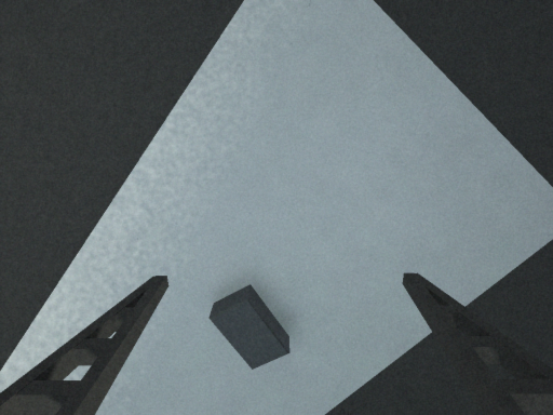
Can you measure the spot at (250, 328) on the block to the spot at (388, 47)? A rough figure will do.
Straight line: 21 cm.
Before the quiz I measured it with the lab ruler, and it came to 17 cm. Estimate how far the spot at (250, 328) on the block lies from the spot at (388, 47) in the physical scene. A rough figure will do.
Straight line: 17 cm.
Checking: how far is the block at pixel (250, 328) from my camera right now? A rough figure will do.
Depth: 19 cm.
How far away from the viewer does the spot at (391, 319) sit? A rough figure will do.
Depth: 21 cm.
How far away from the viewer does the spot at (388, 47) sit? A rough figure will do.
15 cm from the camera.
